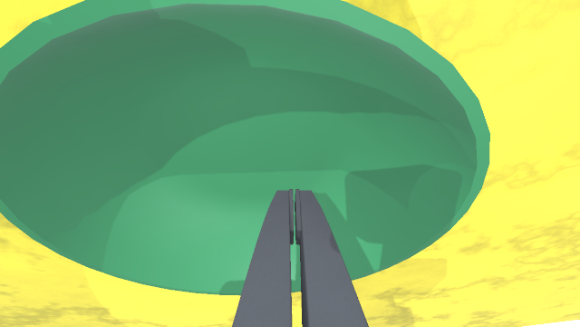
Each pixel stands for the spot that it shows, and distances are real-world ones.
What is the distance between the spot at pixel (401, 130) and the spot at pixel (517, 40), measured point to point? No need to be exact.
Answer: 4 centimeters
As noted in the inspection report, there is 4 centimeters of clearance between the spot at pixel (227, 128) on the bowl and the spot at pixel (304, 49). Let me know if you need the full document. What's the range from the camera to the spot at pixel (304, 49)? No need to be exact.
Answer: 7 centimeters
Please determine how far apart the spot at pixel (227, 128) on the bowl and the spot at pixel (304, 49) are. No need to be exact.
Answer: 4 centimeters
